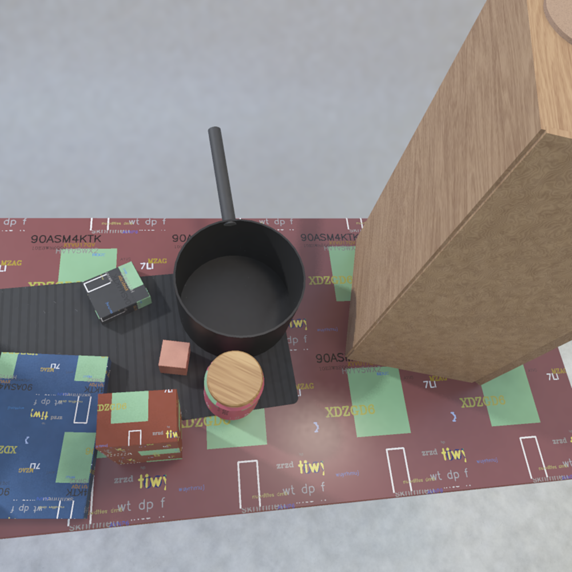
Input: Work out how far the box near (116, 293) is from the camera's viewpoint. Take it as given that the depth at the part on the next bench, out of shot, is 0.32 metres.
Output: ~0.805 metres
